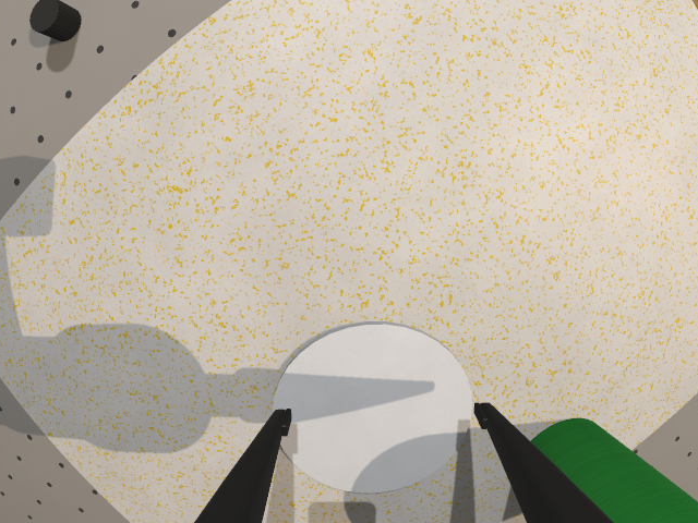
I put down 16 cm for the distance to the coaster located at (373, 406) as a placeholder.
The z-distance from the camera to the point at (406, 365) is 19.8 cm.
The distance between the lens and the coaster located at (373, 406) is 20.2 cm.
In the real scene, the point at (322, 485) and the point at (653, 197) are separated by 22.8 cm, point to point.
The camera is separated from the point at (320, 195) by 18.6 cm.
